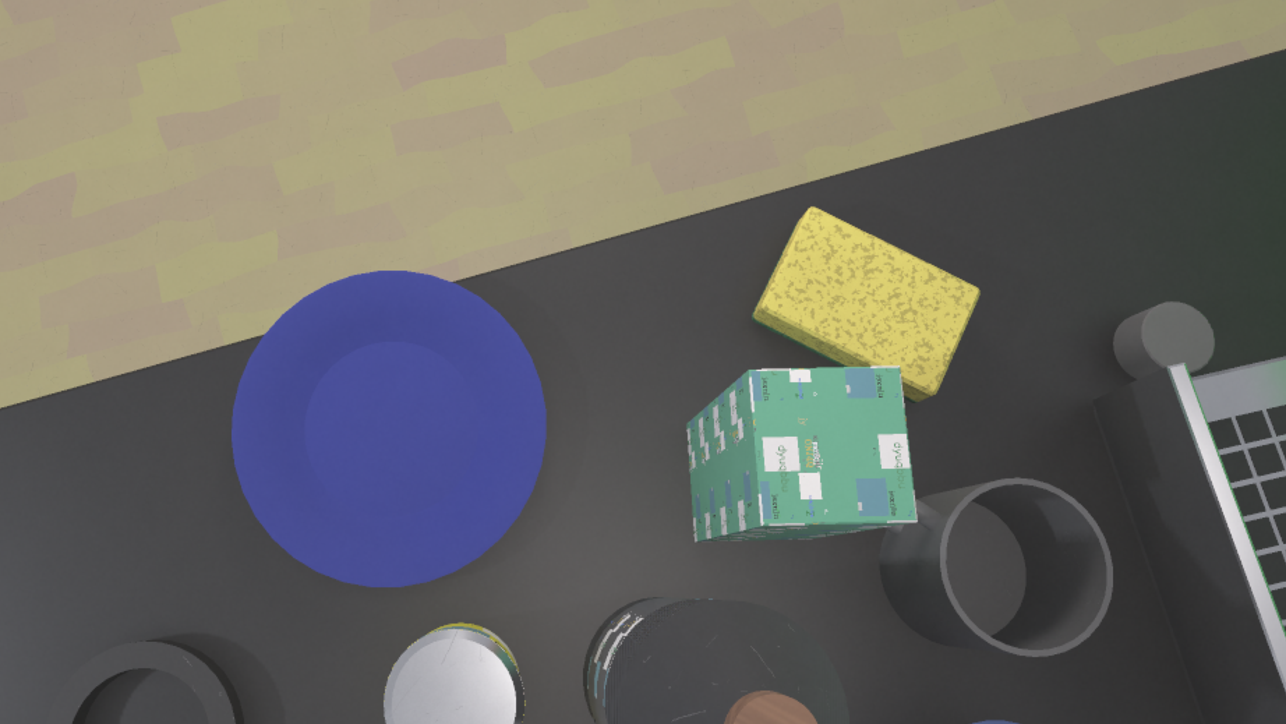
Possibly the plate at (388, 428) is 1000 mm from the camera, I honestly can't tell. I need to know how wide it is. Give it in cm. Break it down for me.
Depth ~ 74.5 cm
Opposite edges: (232, 428), (544, 428)
Apparent size = 544 - 232 = 312 px
Focal length ~ 1310 px
Real size = depth * apparent size / focal length = 74.5 * 312 / 1310 = 17.7 cm
